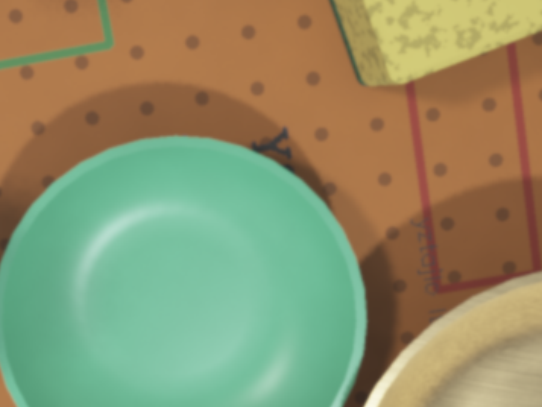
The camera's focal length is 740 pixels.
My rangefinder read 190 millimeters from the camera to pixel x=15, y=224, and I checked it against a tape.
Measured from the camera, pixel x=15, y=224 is 190 millimeters away.
